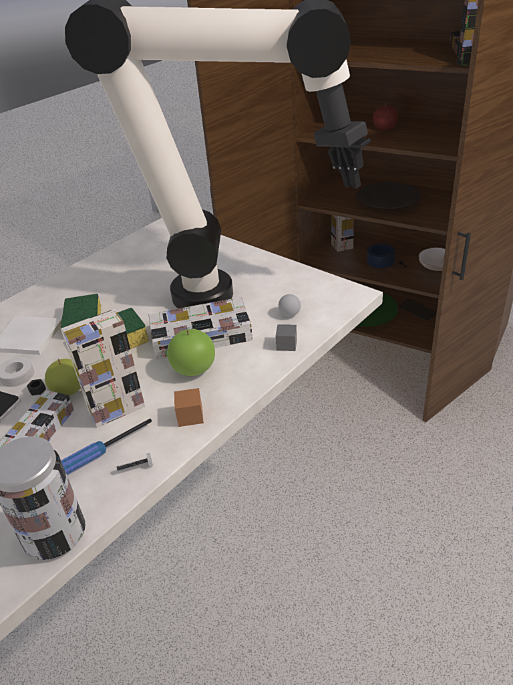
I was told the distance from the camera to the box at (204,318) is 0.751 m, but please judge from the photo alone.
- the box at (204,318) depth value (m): 1.105
